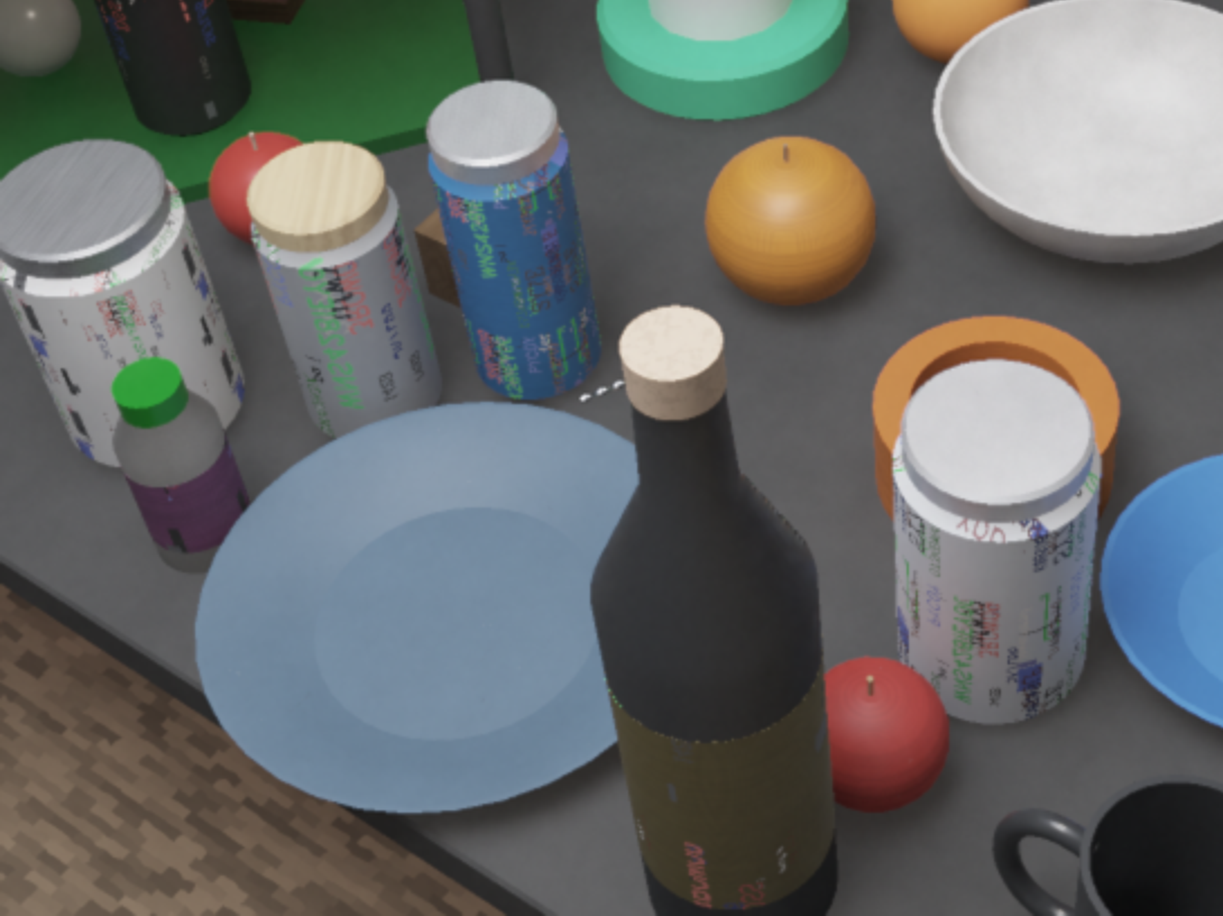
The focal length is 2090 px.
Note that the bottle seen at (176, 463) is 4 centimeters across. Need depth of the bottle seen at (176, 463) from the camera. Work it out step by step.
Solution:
Real size = 4.0 cm (given)
Opposite edges: (128, 484), (227, 442)
Size in the image = sqrt((227 - 128)**2 + (484 - 442)**2) = 108 px
Distance from the camera = focal length * real size / size in the image = 2090 * 4.0 / 108 = 77.4 cm
